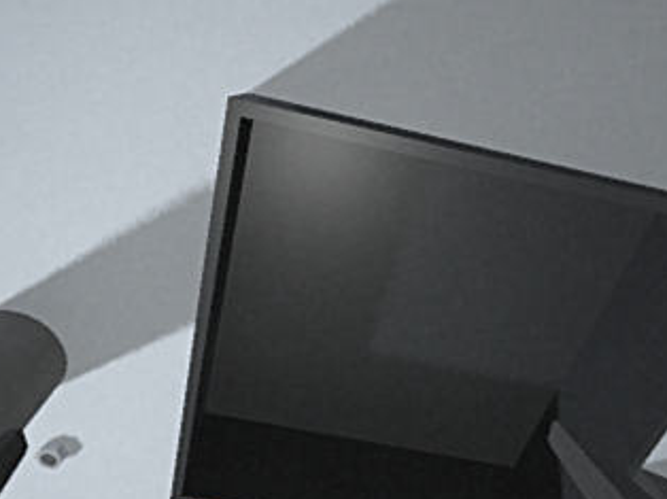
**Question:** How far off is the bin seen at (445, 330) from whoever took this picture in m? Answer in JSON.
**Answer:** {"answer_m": 0.217}

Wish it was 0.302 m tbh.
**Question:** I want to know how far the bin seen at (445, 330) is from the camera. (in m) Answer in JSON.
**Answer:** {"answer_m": 0.217}

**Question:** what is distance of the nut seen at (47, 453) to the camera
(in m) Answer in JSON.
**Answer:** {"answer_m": 0.22}

